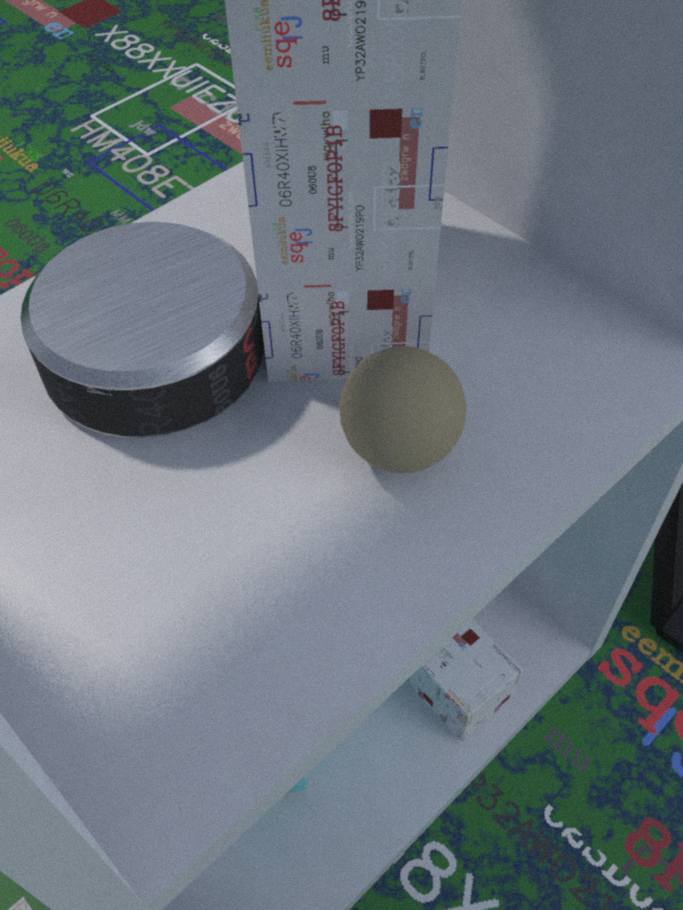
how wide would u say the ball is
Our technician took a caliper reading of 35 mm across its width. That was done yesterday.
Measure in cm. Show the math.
Real span: about 3.5 cm (your figure)
No estimate is needed, so the answer is 3.5 cm.
